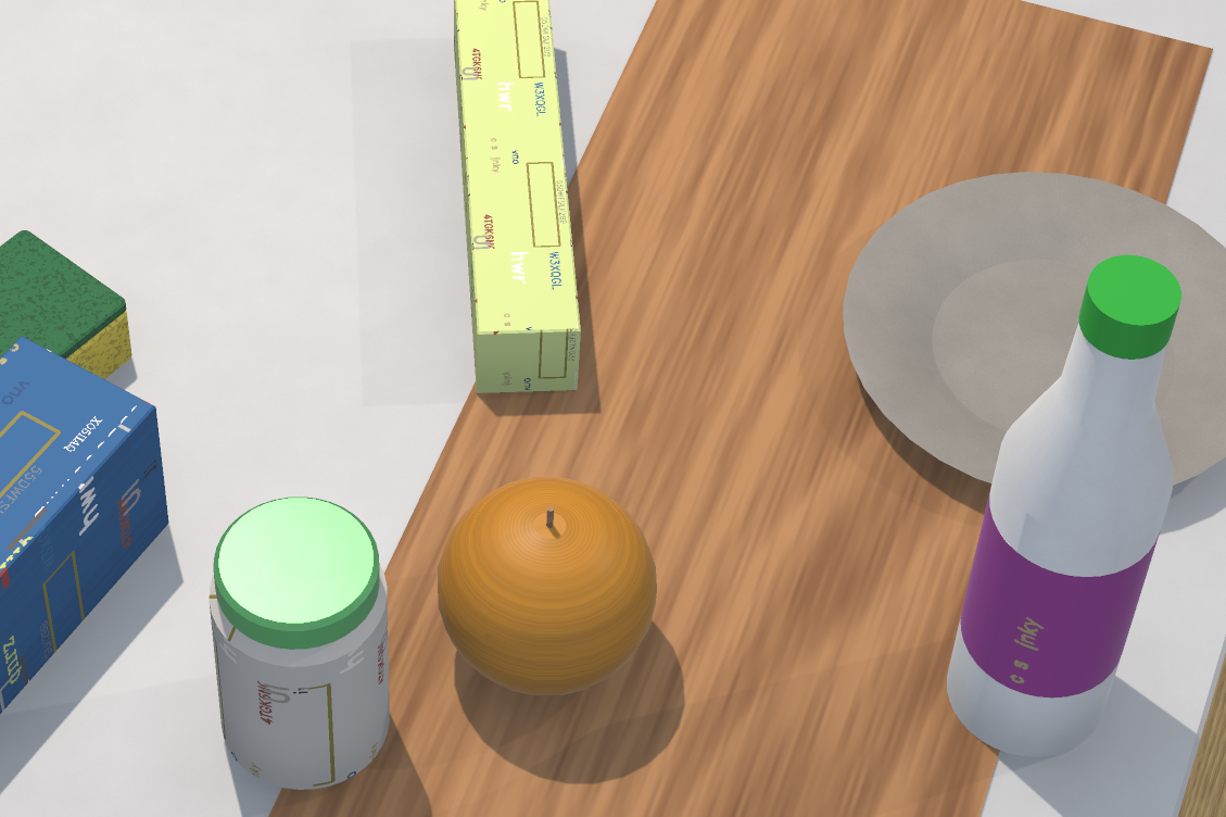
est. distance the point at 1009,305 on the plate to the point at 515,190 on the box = 21 centimetres
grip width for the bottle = 6 centimetres
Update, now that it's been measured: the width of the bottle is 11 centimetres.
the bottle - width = 11 centimetres
